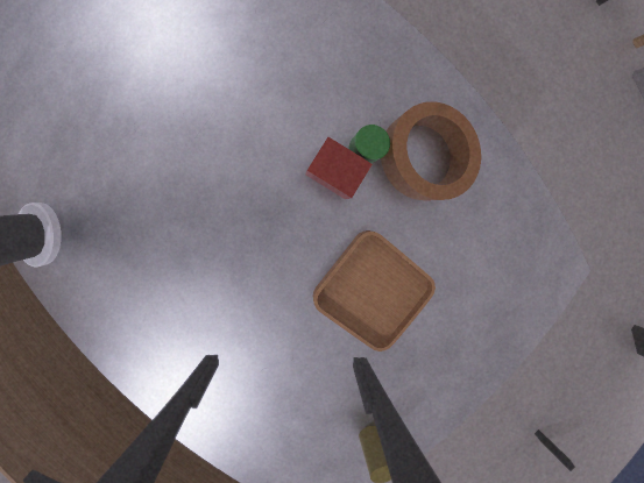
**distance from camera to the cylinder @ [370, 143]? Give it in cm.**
31.4

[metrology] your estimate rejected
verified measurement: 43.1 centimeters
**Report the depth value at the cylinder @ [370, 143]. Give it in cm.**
43.1

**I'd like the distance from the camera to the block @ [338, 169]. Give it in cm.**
42.7

